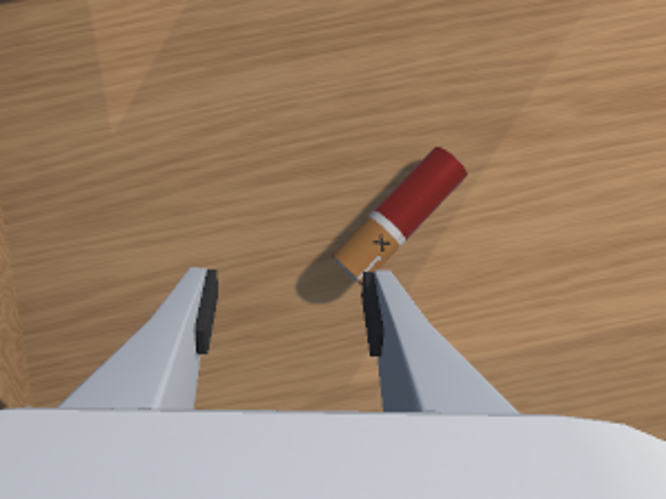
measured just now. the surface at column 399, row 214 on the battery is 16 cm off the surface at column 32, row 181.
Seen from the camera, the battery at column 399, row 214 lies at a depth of 25 cm.
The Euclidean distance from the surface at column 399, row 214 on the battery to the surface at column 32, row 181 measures 16 cm.
